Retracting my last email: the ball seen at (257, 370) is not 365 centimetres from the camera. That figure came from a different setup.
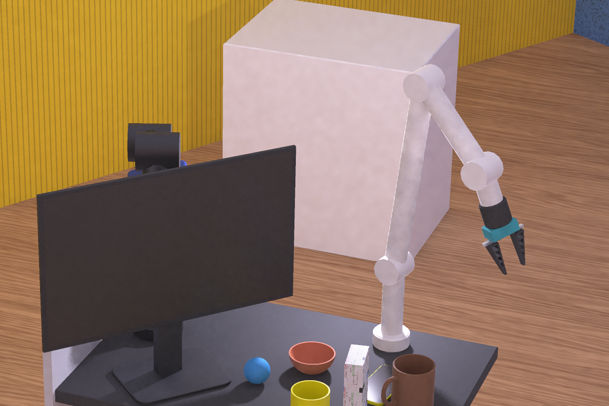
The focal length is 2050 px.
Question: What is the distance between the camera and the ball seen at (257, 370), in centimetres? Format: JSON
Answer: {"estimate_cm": 432}

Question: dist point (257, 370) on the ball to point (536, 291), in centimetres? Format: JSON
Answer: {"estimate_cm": 225}

